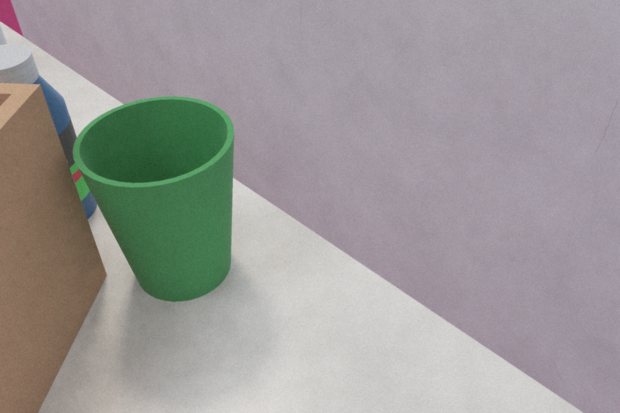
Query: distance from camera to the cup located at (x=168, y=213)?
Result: 280 millimeters.
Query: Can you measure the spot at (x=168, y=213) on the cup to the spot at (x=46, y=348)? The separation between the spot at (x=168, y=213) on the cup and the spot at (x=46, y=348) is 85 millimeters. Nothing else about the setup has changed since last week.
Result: 85 millimeters.
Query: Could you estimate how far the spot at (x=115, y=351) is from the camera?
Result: 307 millimeters.
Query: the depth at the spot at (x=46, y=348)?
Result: 287 millimeters.
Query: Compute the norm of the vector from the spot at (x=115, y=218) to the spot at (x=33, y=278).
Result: 43 millimeters.
